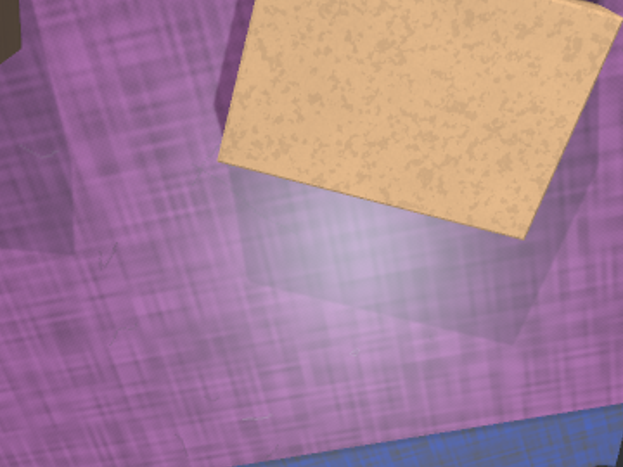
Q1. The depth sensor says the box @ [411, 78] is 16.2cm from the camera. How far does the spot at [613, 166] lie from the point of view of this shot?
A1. That's 18.7cm.

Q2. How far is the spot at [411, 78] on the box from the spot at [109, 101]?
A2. I get 6.5cm.

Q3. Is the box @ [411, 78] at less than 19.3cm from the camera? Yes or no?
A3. yes

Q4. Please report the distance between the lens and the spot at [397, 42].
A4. 15.9cm.

